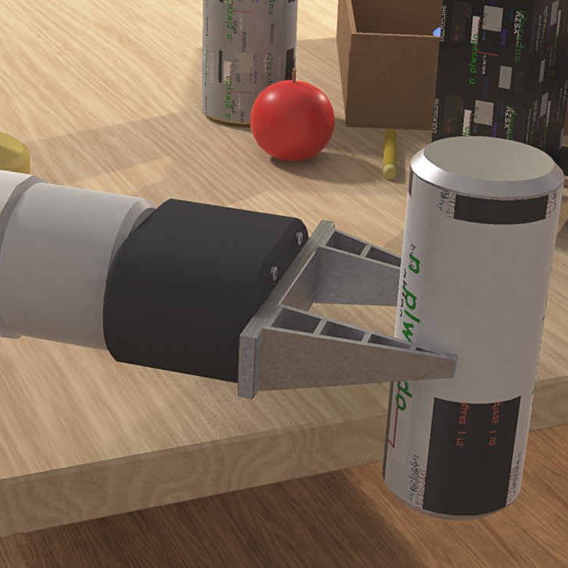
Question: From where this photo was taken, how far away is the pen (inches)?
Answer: 40.8 in

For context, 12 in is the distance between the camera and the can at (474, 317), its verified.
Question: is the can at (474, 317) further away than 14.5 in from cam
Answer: no

